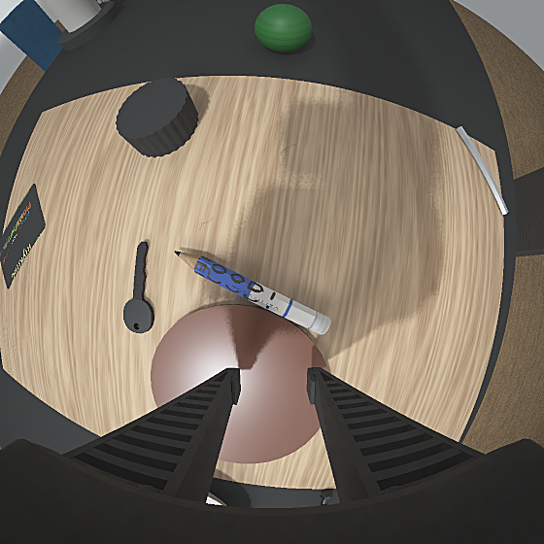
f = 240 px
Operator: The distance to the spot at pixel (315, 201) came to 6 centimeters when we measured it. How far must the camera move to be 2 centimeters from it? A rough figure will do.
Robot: 4 centimeters.
